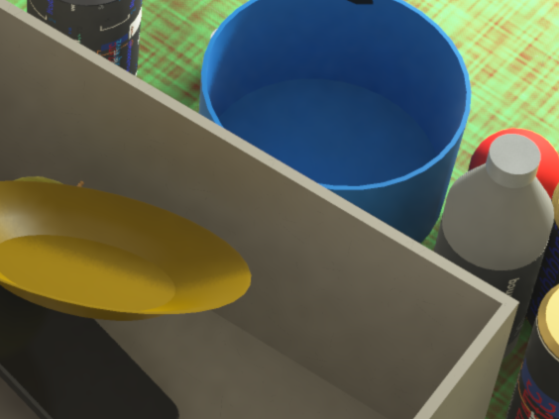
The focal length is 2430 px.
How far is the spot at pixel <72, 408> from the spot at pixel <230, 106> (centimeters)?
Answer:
roughly 28 cm
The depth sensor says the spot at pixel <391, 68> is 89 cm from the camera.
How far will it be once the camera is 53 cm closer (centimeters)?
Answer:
36 cm
